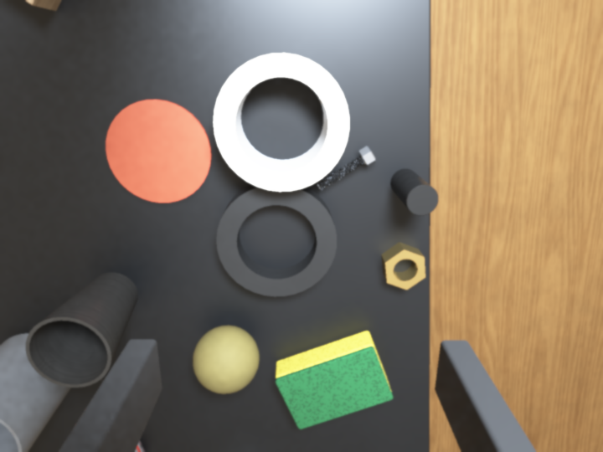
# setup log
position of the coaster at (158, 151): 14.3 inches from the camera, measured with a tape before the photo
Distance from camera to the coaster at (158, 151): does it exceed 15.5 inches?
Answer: No.
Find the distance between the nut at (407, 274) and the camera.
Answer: Around 15.9 inches.
